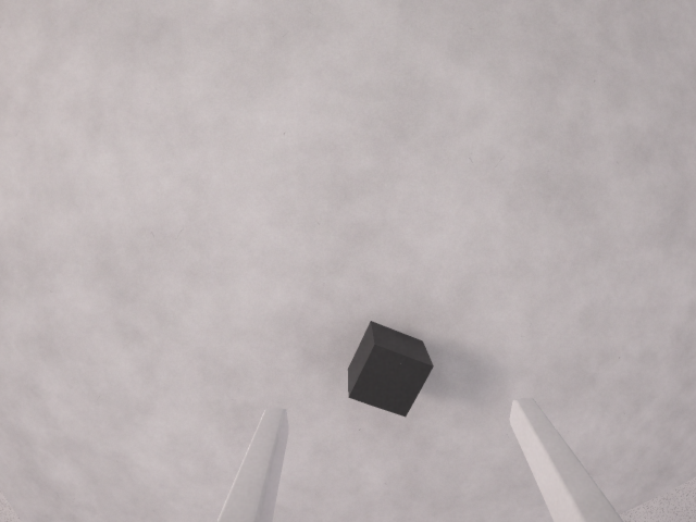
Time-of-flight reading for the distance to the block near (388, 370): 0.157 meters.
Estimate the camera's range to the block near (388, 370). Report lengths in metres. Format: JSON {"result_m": 0.157}
